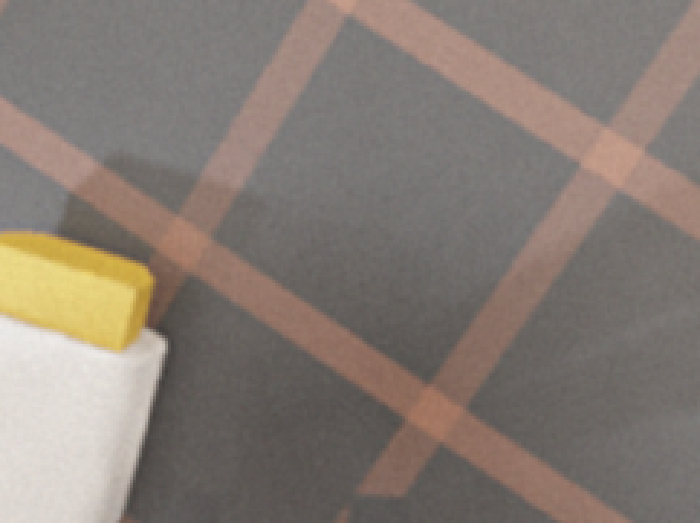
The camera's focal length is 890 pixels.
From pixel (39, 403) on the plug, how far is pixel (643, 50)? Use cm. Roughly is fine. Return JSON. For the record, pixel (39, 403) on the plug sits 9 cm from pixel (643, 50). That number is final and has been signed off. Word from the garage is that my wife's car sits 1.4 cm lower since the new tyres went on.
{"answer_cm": 9}
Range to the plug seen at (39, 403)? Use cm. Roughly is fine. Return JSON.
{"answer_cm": 12}
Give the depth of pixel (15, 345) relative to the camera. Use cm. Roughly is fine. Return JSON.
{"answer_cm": 12}
